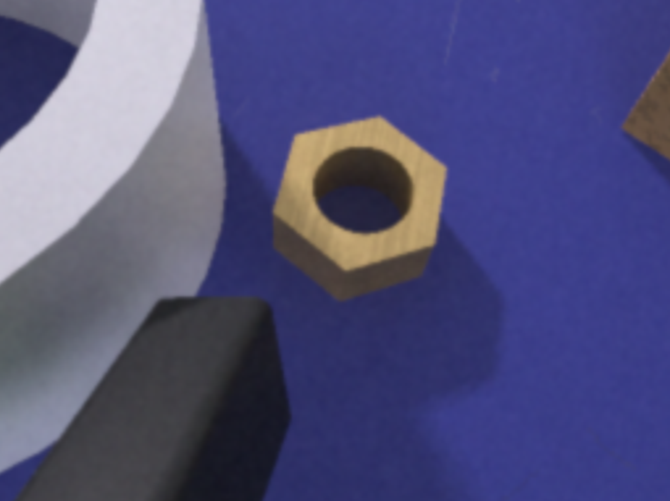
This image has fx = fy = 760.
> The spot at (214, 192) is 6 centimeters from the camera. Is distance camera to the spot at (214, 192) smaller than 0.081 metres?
Yes.
